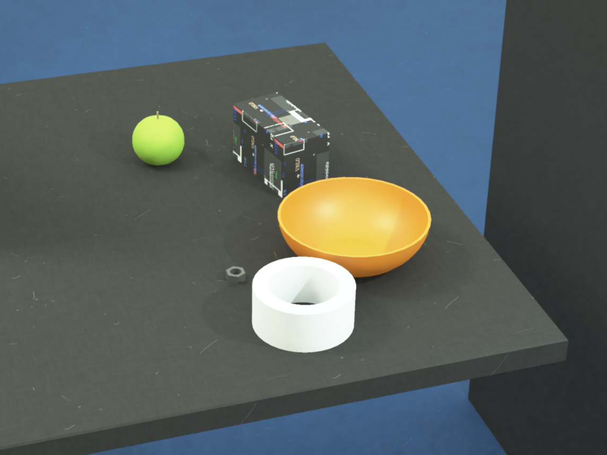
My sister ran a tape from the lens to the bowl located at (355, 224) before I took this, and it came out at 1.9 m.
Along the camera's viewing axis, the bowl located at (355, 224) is 1.9 m out.
